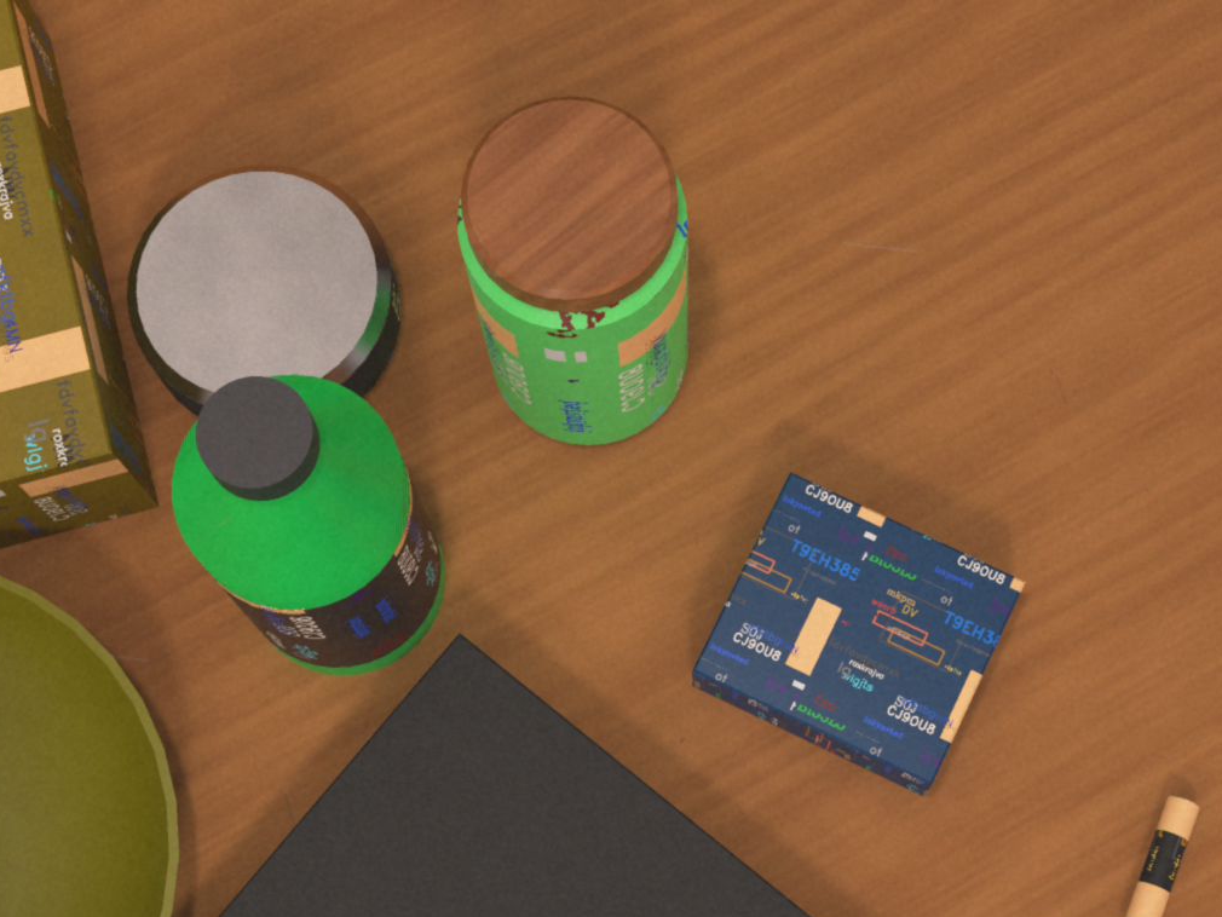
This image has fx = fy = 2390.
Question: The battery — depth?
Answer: 75 cm

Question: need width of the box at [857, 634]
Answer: 8.2 cm

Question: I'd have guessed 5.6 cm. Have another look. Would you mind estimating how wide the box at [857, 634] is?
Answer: 8.2 cm

